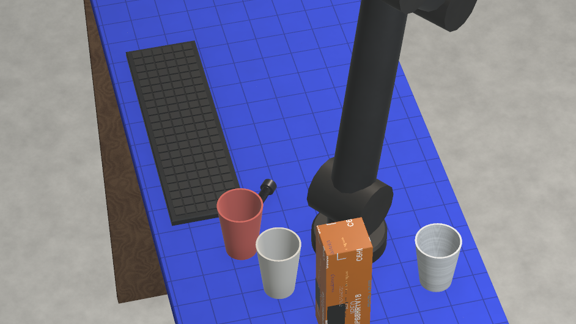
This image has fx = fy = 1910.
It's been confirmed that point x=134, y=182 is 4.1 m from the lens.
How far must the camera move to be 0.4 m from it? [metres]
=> 3.7
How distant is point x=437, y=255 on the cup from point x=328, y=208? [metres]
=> 0.2
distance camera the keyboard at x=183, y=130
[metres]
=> 3.39
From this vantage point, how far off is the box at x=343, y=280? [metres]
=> 2.97
